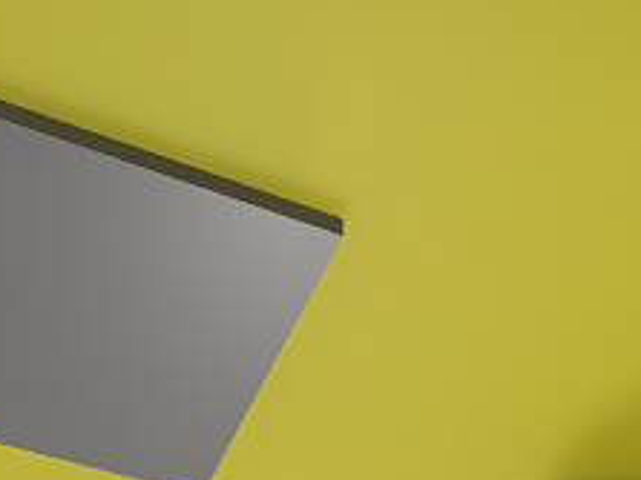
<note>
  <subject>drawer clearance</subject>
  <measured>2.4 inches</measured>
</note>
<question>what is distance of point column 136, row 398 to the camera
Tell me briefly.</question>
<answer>The distance between the lens and point column 136, row 398 is 9 inches.</answer>
